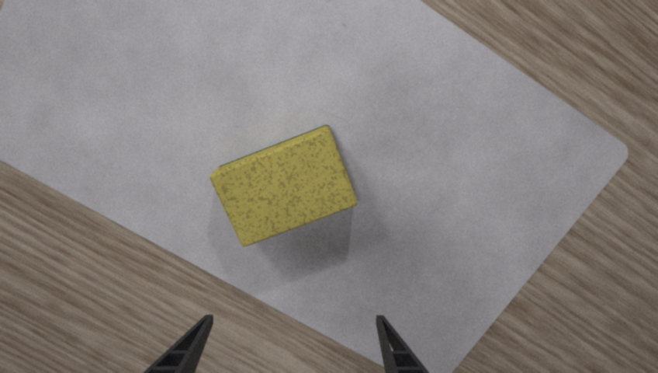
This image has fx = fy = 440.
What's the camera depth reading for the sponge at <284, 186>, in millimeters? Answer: Around 347 millimetres.
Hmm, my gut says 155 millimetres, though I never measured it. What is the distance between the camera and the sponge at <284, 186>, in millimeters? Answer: Depth: 347 millimetres.
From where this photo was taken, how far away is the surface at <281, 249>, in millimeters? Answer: The surface at <281, 249> sits about 396 millimetres away.
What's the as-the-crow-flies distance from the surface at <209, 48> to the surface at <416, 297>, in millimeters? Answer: About 283 millimetres apart.
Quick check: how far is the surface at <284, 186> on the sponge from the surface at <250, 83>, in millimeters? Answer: Somewhere around 89 millimetres.
